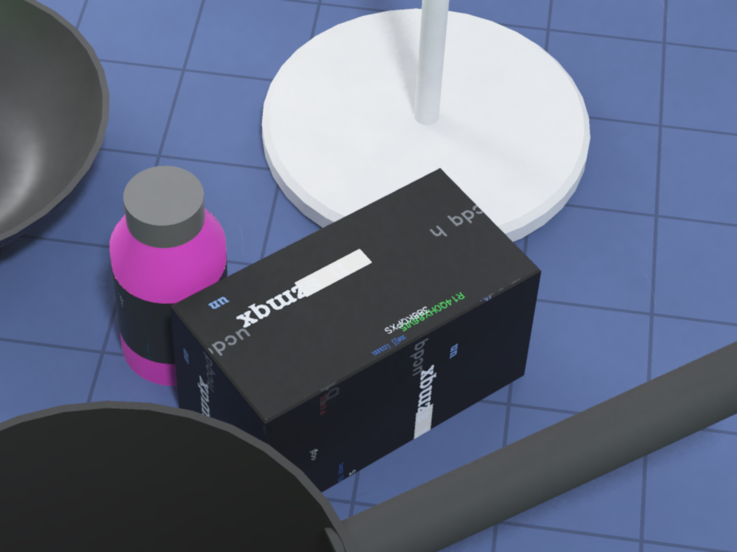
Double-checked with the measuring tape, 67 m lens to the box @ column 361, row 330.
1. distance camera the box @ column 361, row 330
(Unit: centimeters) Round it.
Roughly 67 cm. The 67 m figure must have the wrong number or unit.
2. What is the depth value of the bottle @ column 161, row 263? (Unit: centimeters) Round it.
68 cm
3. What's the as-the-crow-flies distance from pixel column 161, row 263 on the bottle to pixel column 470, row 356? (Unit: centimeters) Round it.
12 cm
